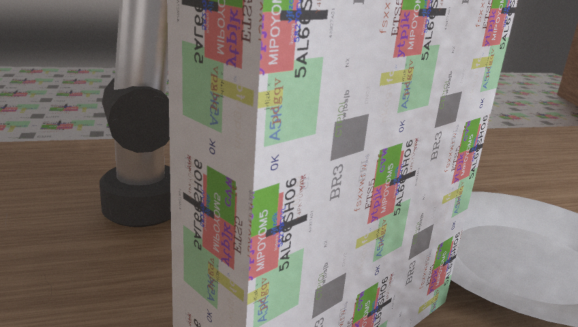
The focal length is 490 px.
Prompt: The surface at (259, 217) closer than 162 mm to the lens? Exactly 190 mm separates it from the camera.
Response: No

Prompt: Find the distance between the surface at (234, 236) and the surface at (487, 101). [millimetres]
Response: Straight line: 188 mm.

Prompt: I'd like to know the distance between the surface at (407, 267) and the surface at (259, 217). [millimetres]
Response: It comes to 144 mm.

